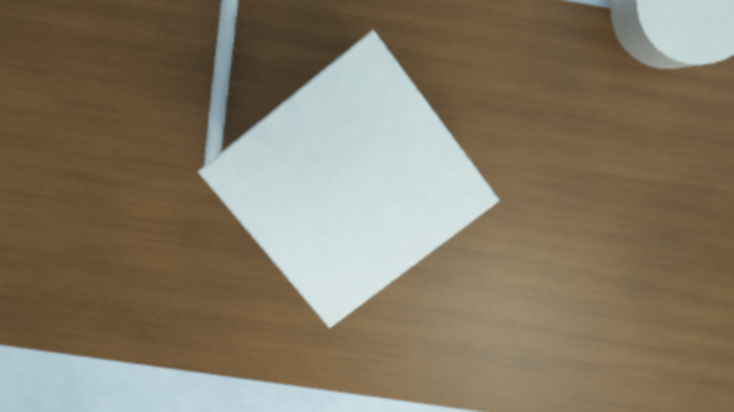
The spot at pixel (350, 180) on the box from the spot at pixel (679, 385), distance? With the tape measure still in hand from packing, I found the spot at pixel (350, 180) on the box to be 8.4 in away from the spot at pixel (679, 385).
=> 8.4 in.
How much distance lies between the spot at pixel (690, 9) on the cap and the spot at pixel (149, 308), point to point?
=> 10.9 in.
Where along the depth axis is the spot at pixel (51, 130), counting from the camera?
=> 10.7 in.
